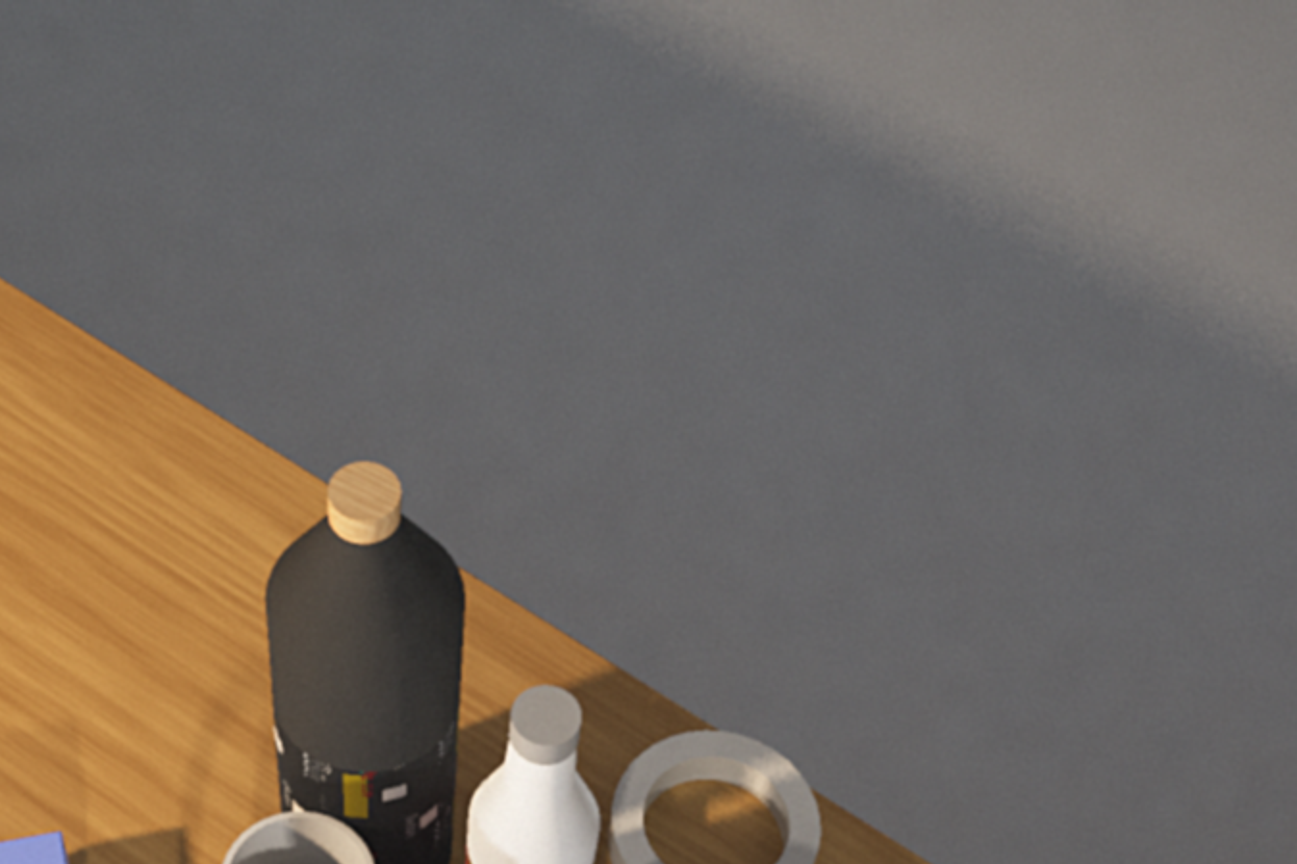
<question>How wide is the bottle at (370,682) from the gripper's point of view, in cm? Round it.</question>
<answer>8 centimetres.</answer>
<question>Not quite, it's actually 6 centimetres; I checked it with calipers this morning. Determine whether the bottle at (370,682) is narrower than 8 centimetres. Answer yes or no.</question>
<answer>Yes.</answer>
